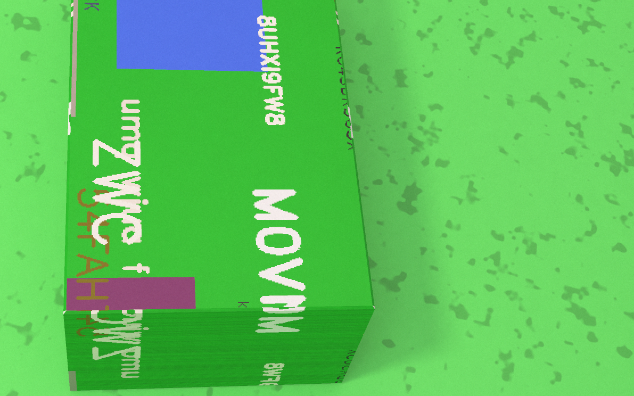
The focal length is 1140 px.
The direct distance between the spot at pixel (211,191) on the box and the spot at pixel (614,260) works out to 171 millimetres.
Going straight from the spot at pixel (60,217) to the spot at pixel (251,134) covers 88 millimetres.
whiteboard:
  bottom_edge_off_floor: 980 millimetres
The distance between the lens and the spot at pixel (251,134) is 369 millimetres.
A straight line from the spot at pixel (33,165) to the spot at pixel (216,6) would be 93 millimetres long.
